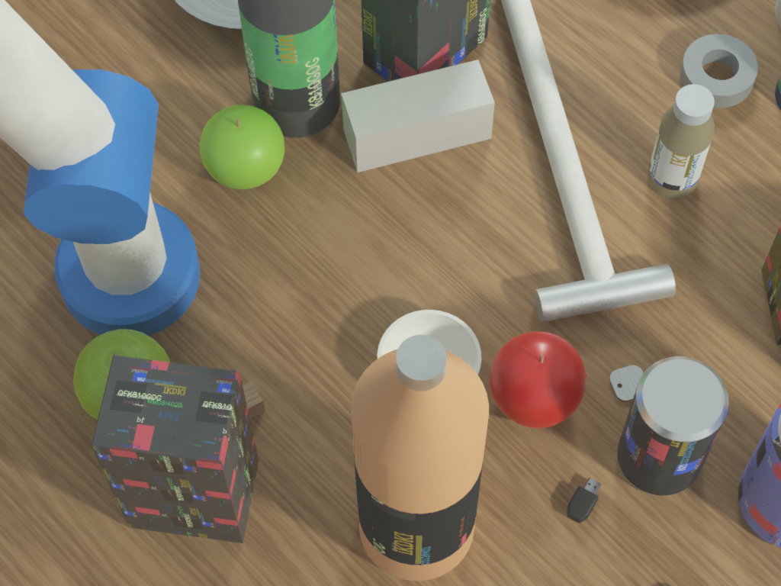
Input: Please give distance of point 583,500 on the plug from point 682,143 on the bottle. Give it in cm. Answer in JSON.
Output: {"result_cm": 29.5}
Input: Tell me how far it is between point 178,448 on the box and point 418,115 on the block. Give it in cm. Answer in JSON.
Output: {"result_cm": 39.3}
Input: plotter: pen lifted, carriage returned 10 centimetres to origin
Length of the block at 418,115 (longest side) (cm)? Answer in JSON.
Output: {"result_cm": 12.7}
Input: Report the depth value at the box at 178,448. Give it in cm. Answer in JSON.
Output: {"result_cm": 110}
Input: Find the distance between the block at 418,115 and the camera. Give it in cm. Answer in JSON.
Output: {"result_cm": 135.4}
